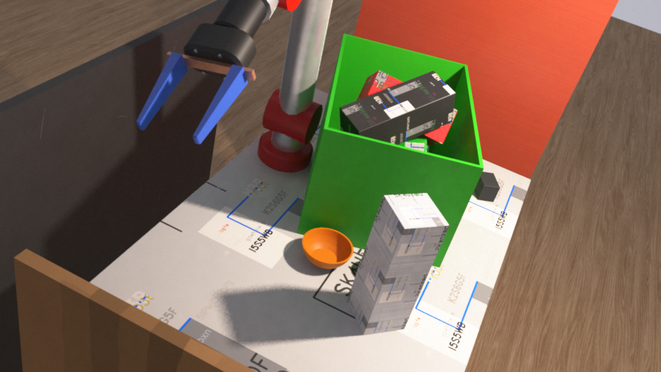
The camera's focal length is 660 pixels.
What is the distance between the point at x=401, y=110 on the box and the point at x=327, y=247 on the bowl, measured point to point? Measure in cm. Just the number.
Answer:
26.5
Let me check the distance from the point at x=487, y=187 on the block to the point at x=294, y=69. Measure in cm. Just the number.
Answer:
47.2
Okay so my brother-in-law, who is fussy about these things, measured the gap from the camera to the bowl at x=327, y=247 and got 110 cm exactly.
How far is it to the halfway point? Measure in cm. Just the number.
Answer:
55
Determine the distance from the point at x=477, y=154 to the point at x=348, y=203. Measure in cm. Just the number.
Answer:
21.9
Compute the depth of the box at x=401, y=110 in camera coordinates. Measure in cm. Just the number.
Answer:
105.5
